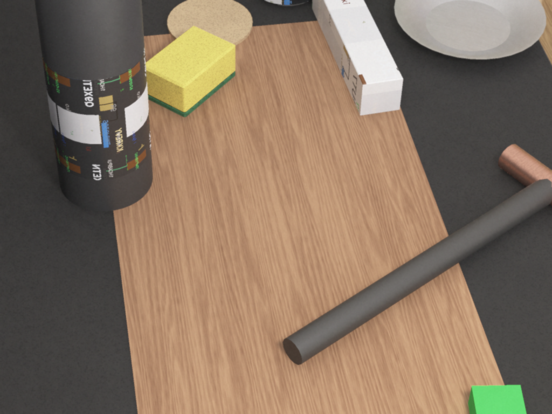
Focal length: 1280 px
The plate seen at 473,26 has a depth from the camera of 1.386 m.
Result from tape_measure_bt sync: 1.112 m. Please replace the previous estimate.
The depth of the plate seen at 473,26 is 1.112 m.
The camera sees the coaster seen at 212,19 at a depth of 1.11 m.
